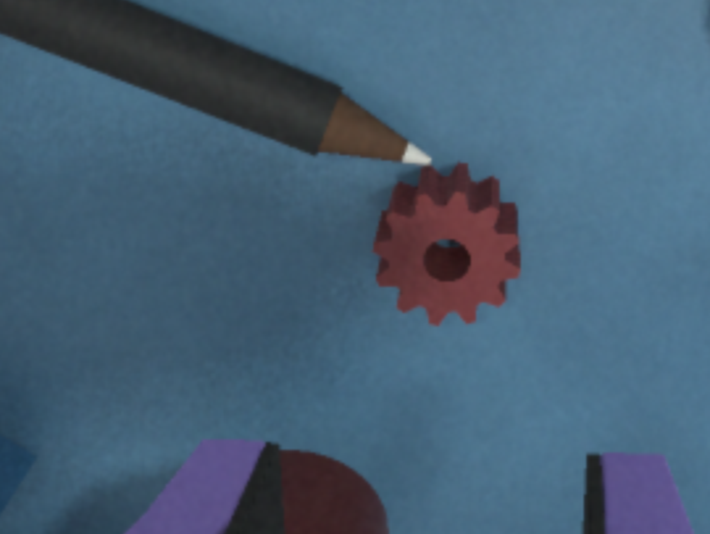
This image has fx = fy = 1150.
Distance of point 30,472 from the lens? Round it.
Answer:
12 inches.
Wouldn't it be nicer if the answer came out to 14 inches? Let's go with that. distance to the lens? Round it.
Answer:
12 inches.
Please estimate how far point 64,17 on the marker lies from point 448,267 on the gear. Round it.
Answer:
4 inches.
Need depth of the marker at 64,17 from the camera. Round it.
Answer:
10 inches.
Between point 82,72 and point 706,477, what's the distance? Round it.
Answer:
7 inches.
